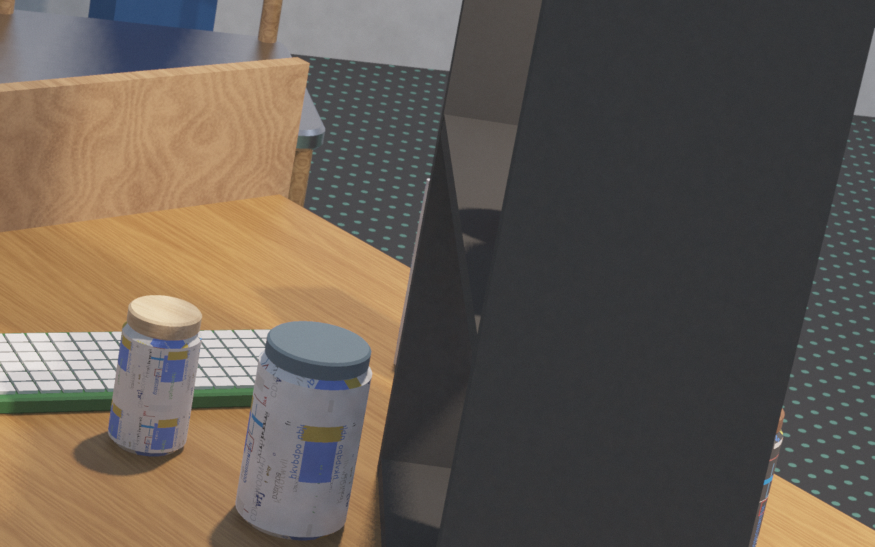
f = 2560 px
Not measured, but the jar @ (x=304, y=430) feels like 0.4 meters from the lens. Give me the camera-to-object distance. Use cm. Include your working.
True size ≈ 16.6 cm
Edges: (286, 538), (322, 323)
Size in pixels = √((322 − 286)² + (538 − 323)²) = 218 px
Depth = focal length × true size / size in pixels = 2560 × 16.6 / 218 = 194.9 cm
